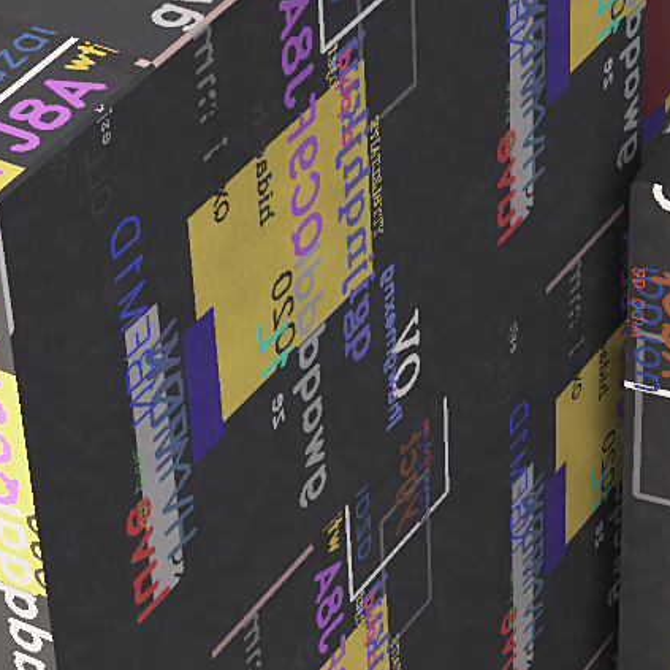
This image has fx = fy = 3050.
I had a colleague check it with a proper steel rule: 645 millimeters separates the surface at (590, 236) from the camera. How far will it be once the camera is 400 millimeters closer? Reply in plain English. It works out to 245 millimeters.
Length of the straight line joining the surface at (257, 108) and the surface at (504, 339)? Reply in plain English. 132 millimeters
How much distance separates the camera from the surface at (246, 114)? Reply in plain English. 503 millimeters from the camera.
